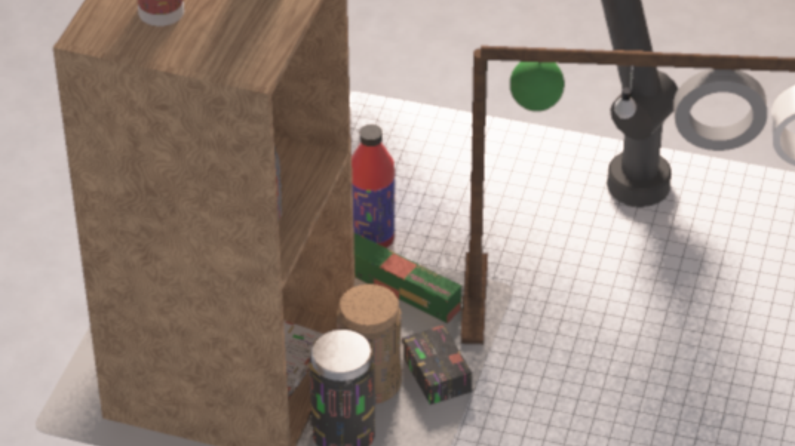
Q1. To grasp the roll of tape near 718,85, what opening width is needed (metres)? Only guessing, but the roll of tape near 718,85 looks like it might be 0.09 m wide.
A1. 0.11 m

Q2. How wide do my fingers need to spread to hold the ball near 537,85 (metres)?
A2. 0.07 m

